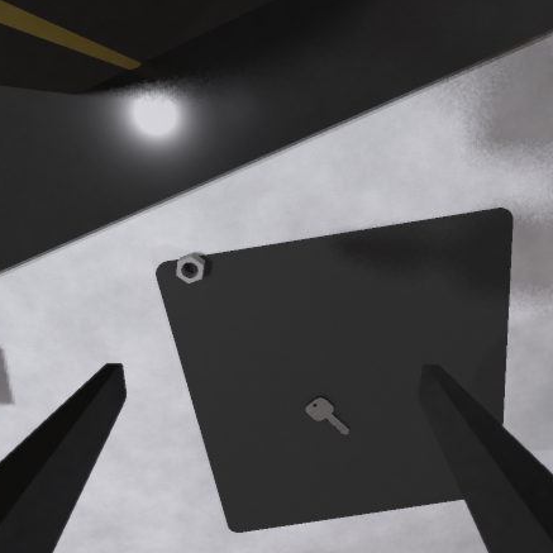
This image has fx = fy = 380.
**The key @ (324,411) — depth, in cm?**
35.2

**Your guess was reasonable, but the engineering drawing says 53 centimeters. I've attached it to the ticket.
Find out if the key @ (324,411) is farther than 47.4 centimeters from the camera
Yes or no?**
Yes.

